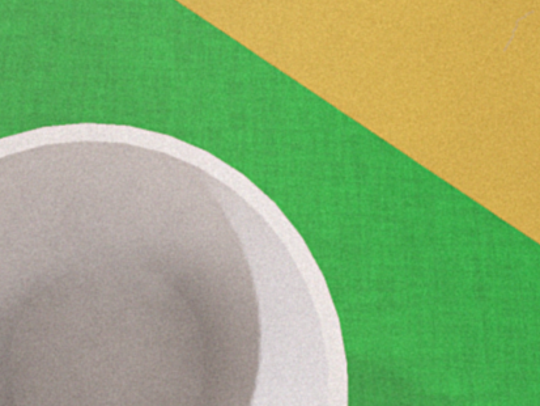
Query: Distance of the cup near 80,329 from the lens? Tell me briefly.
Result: Maybe 6.4 inches.
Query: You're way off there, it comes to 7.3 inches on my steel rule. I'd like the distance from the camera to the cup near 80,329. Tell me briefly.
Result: Depth: 7.3 inches.
